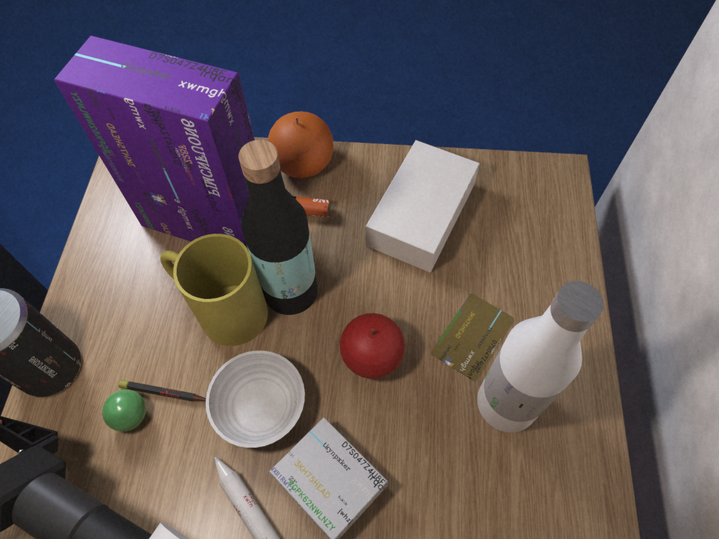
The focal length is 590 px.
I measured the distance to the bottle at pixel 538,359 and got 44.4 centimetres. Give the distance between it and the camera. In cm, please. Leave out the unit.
44.4

